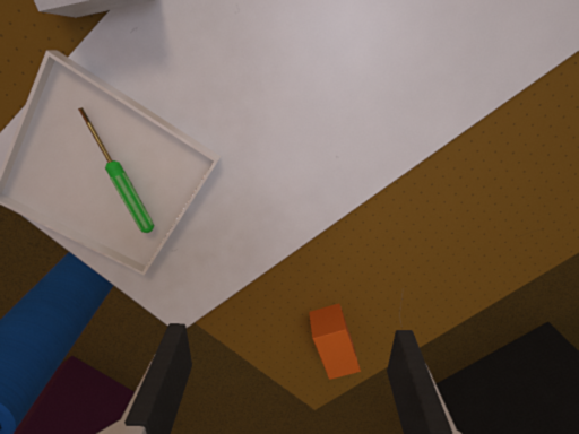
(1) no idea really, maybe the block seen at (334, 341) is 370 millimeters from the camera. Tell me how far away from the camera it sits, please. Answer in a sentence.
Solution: The range from the camera to the block seen at (334, 341) is 301 millimeters.
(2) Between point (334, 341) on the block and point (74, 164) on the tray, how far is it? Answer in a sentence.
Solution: The vector from point (74, 164) on the tray to point (334, 341) on the block has a length of 253 millimeters.
